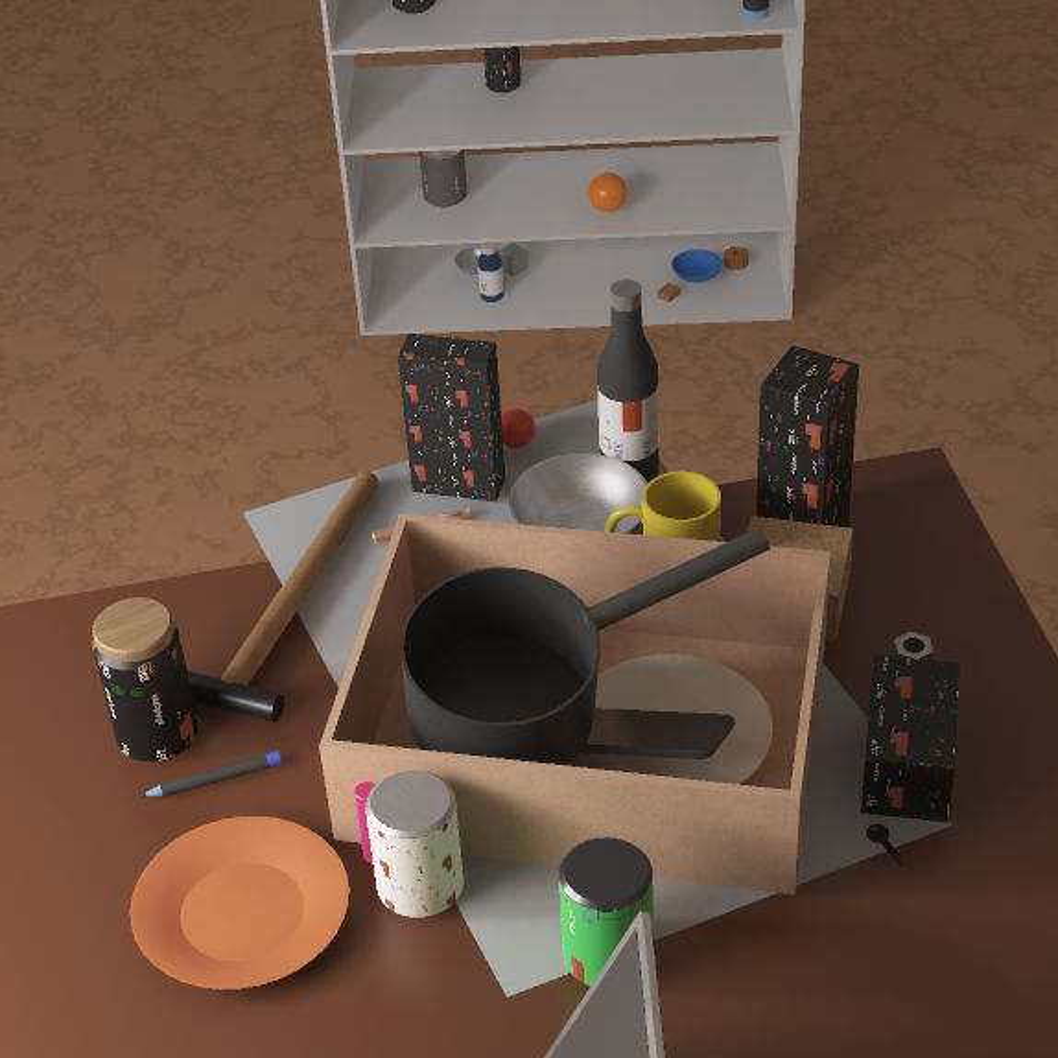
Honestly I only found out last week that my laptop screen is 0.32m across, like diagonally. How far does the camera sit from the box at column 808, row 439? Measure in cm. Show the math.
True size ≈ 9.2 cm
Opposite edges: (760, 432), (854, 438)
Size in the image = √((854 − 760)² + (438 − 432)²) = 94 px
Focal length ≈ 2180 px
Distance = focal length × true size ÷ size in the image = 2180 × 9.2 ÷ 94 = 213.4 cm
